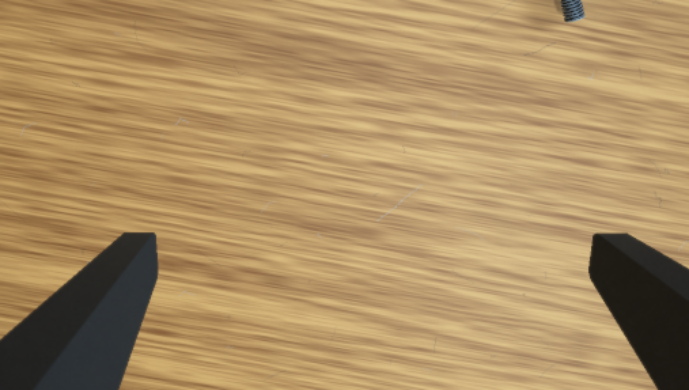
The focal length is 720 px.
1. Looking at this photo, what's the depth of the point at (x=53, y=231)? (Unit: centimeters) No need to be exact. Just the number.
31
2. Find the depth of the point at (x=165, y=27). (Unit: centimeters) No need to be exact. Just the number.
28
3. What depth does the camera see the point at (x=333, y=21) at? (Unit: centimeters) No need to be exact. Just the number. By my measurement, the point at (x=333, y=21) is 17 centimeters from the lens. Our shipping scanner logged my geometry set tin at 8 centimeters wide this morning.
17
